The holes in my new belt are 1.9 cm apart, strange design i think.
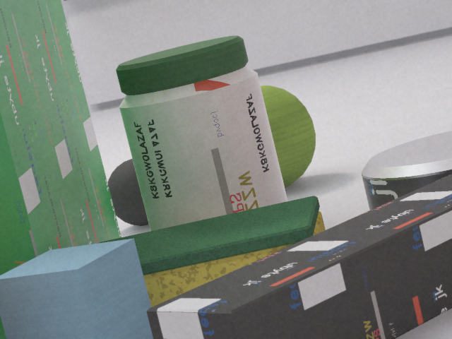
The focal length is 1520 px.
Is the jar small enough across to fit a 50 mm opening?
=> No
